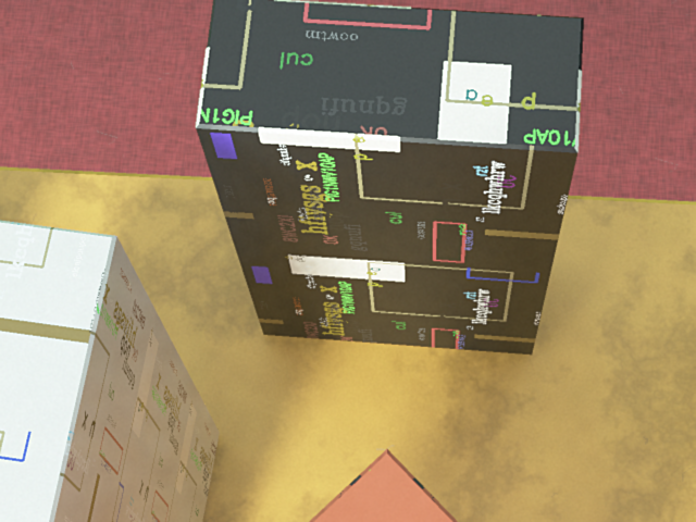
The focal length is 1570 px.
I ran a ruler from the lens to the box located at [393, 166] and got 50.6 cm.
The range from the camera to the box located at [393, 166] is 50.6 cm.
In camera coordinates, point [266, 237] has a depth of 57.9 cm.
